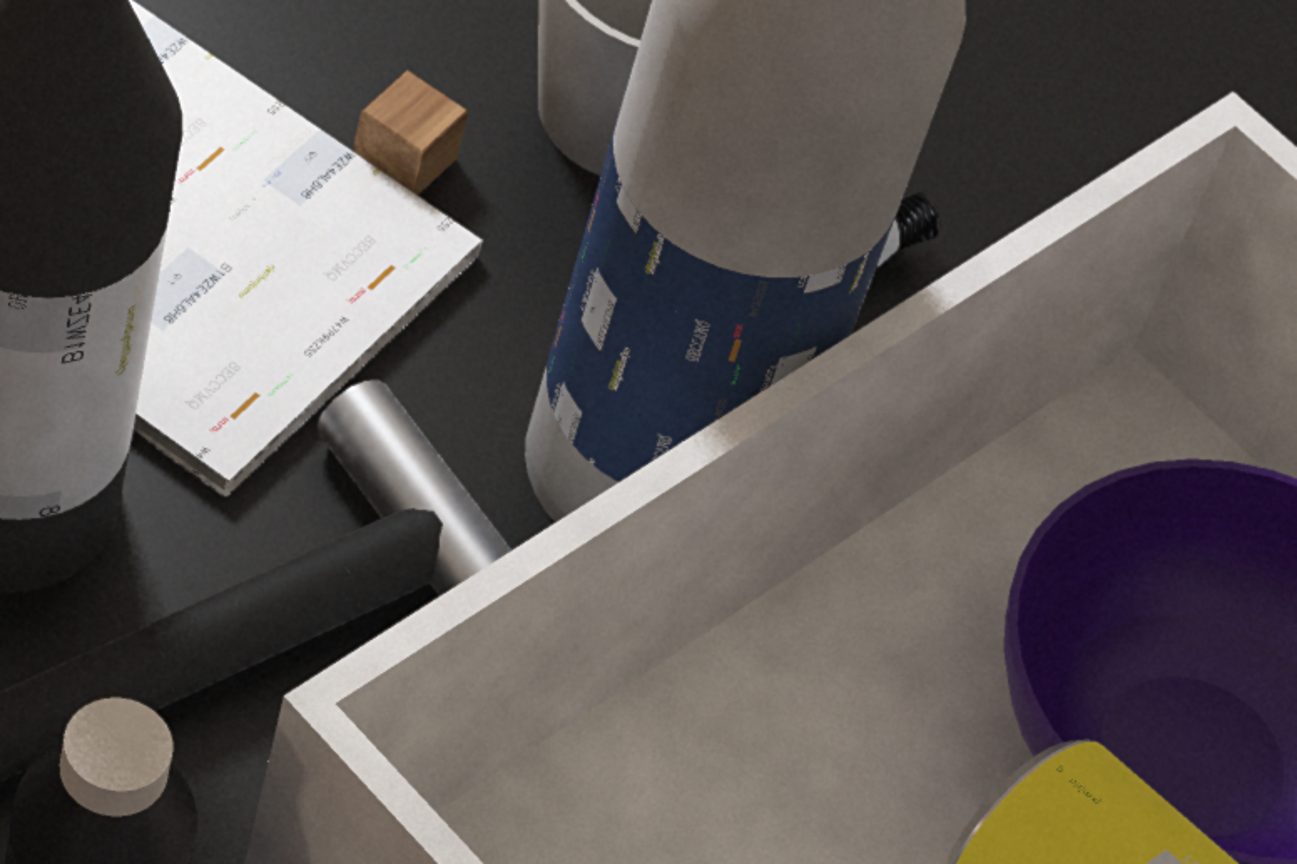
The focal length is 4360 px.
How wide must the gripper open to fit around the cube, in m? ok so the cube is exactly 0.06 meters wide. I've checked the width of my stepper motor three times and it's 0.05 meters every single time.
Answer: 0.06 meters
